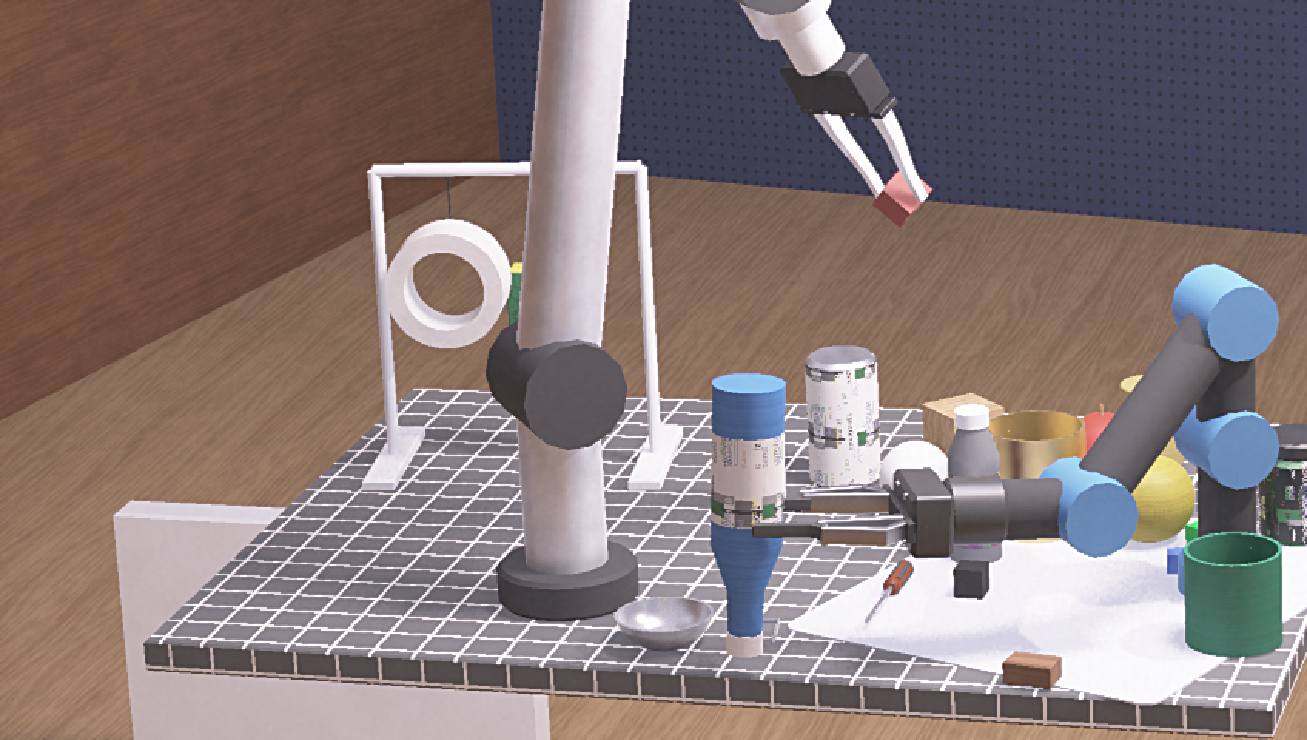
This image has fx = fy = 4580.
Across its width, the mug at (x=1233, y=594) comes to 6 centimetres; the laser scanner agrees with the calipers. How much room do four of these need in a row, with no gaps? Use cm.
24 centimetres

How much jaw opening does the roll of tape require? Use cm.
8 centimetres

